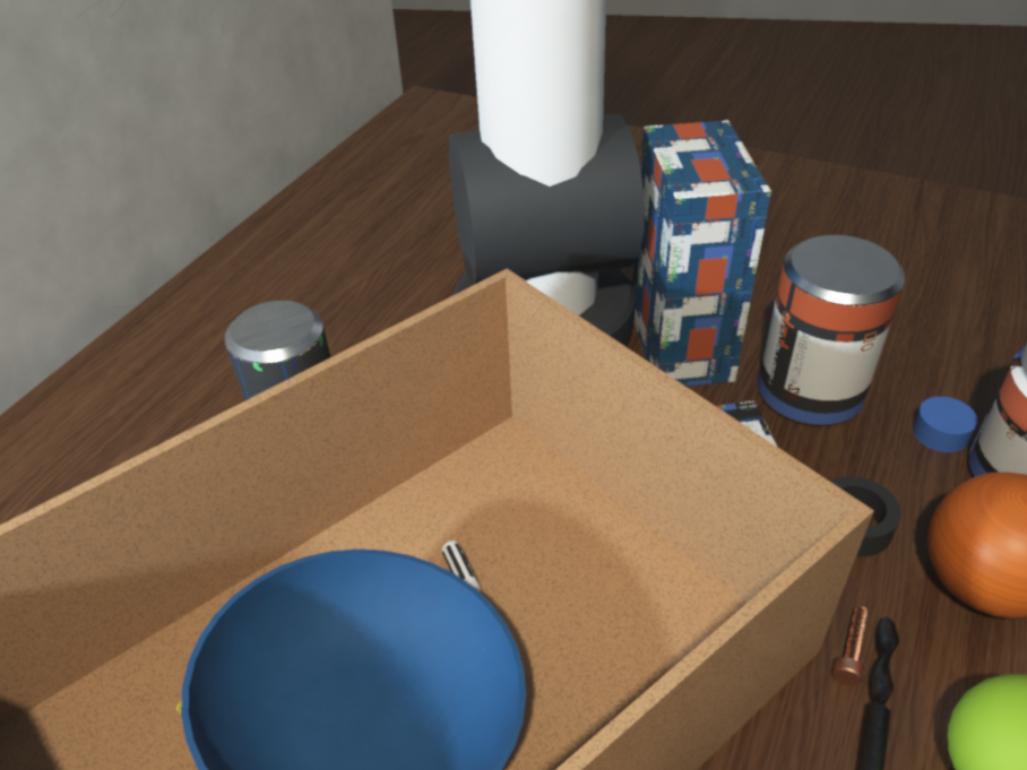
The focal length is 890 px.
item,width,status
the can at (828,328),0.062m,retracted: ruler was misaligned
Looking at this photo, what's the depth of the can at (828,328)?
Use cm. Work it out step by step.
Real size ≈ 7.1 cm
Opposite edges: (774, 311), (881, 347)
Size in pixels = √((881 − 774)² + (347 − 311)²) = 113 px
Distance = focal length × real size / size in pixels = 890 × 7.1 / 113 = 55.9 cm
